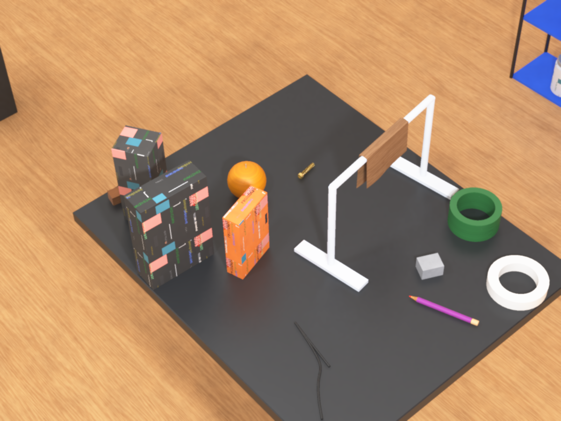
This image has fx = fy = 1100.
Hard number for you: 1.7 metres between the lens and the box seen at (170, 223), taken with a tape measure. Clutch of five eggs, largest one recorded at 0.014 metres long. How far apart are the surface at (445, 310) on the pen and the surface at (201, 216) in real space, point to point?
0.4 metres

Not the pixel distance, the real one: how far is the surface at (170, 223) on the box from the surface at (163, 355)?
0.7 metres

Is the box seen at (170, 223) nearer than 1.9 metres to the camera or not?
yep

